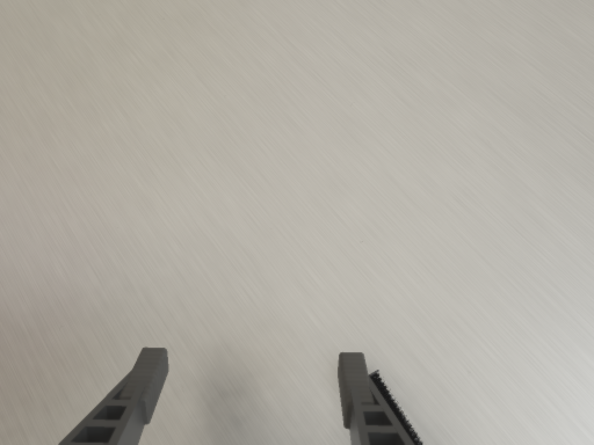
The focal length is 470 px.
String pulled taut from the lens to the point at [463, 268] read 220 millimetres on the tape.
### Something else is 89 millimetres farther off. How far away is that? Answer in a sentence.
That comes to 309 millimetres.

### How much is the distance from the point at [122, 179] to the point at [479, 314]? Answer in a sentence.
It comes to 198 millimetres.

